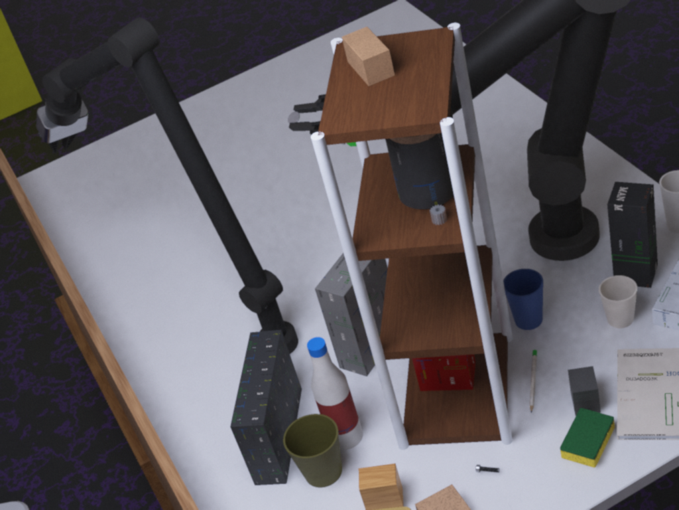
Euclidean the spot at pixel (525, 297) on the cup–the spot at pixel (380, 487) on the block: 0.44 metres.
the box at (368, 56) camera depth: 1.63 metres.
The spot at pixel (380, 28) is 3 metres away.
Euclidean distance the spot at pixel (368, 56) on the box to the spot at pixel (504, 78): 1.17 metres.
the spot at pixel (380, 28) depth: 3 metres.
